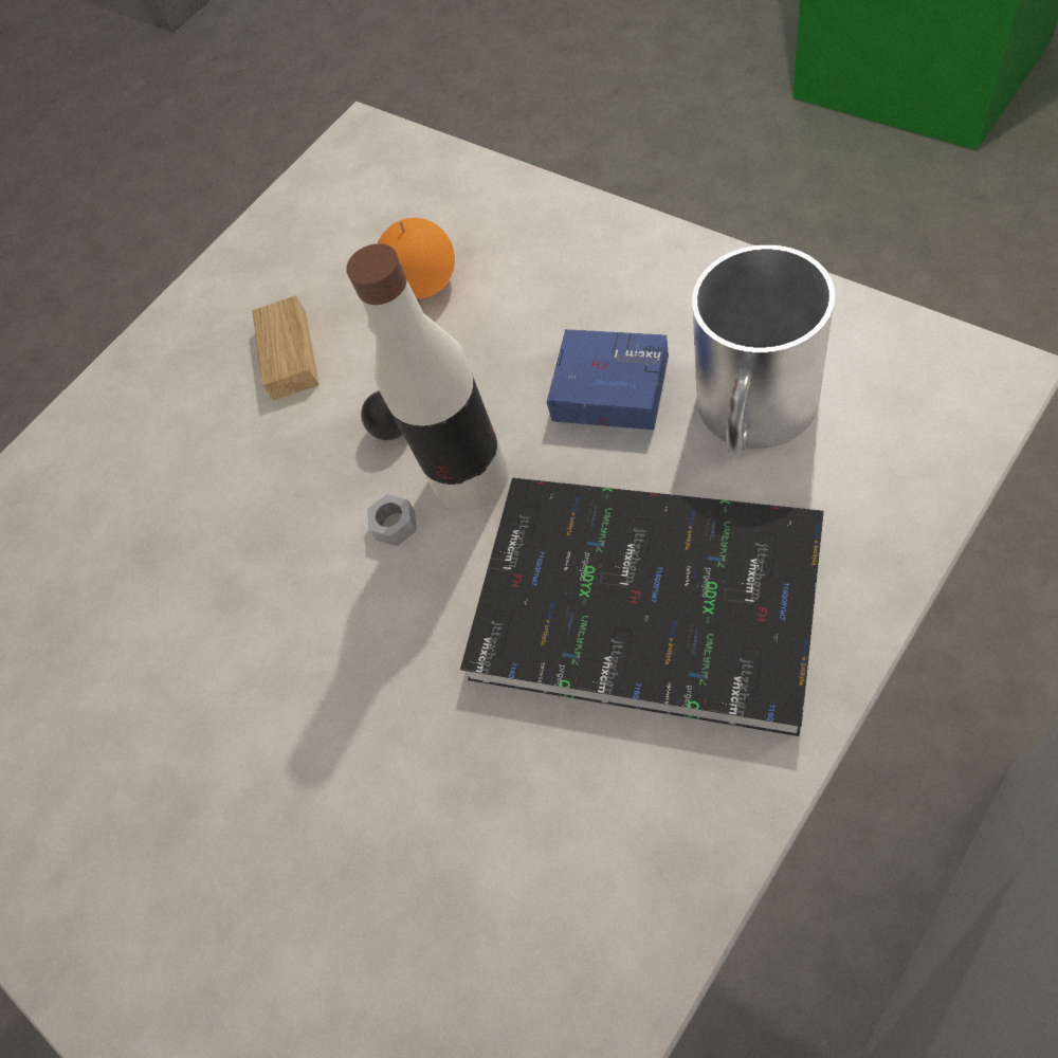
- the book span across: 0.152 m
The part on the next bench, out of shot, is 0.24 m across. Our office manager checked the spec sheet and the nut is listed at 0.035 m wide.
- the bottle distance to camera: 0.574 m
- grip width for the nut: 0.035 m
